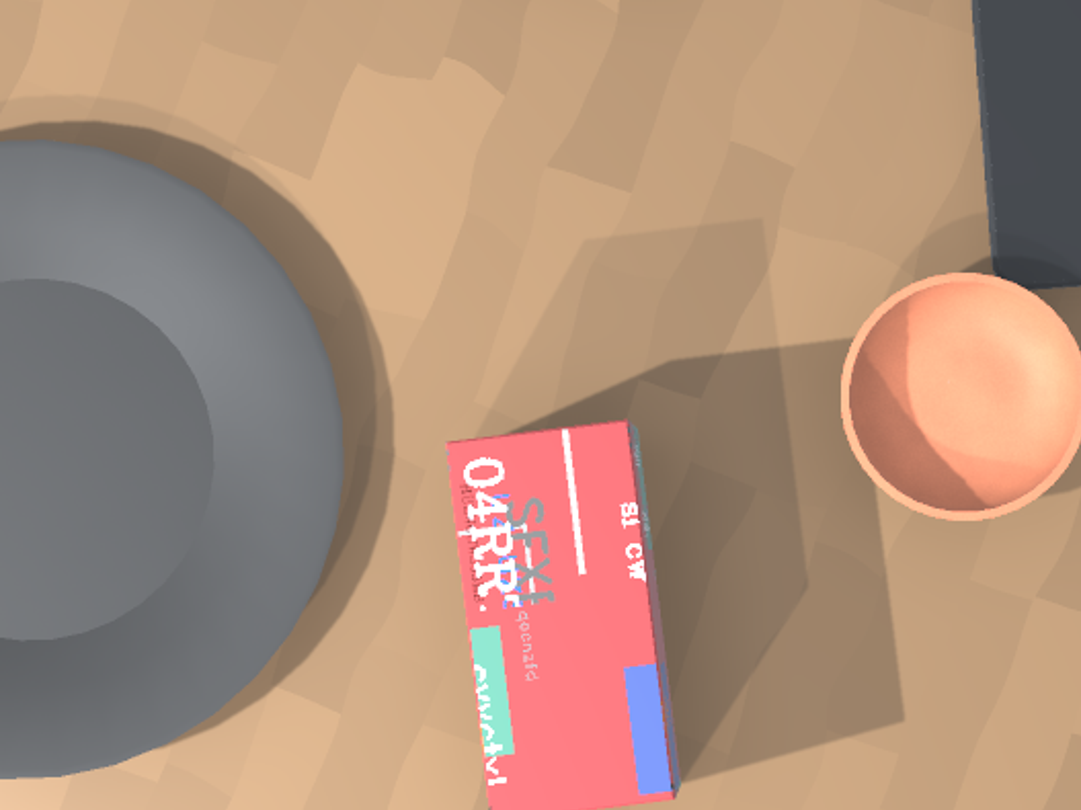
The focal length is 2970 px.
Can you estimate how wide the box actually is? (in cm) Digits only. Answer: 6.2
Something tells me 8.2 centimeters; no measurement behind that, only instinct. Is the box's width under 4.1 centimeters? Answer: no
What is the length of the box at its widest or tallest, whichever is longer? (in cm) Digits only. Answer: 12.3
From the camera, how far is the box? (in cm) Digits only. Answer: 96.6
